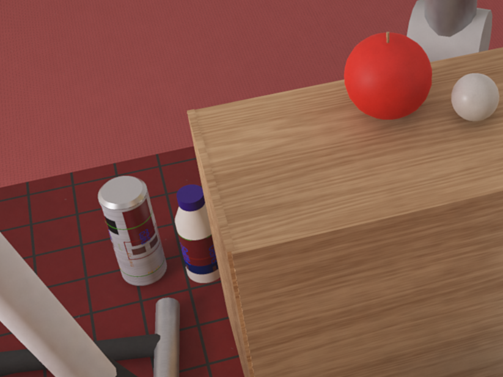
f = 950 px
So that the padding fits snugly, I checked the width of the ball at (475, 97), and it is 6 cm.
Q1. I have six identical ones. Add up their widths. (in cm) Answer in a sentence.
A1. That would be 36 centimeters.

